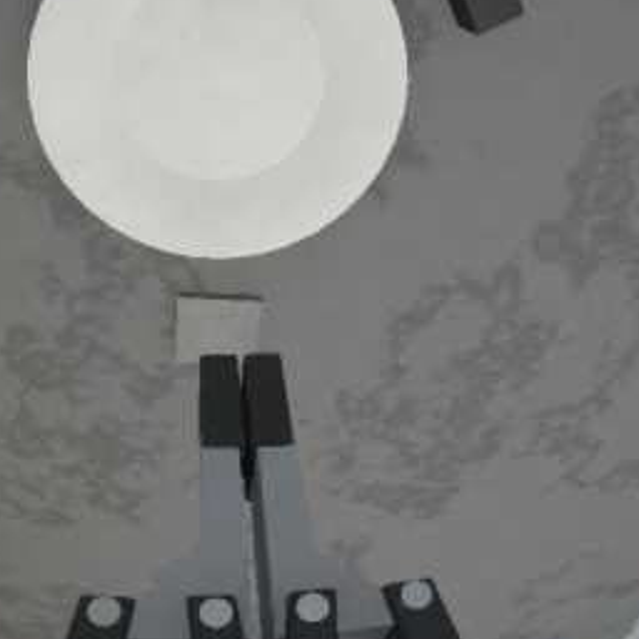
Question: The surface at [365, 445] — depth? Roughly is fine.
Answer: It's about 57 centimeters away.

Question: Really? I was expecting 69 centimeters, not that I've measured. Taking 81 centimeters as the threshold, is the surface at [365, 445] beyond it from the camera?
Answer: No

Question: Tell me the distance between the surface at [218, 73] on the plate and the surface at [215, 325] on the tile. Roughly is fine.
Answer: 19 centimeters or so.

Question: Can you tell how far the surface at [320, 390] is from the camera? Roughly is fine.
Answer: I'd say 52 centimeters.

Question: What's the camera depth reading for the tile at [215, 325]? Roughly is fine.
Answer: Depth: 46 centimeters.

